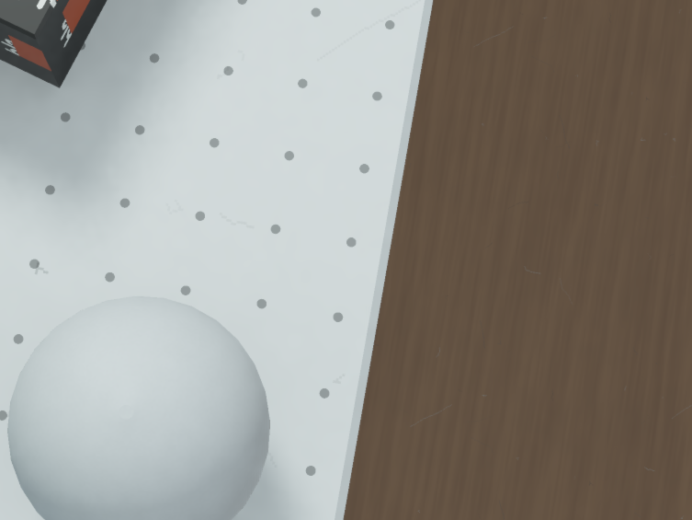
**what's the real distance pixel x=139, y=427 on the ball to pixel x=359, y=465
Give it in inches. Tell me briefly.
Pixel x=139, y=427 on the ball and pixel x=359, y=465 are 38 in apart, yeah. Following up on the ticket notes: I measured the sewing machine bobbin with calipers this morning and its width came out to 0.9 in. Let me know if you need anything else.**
The vector from pixel x=139, y=427 on the ball to pixel x=359, y=465 has a length of 38 in.

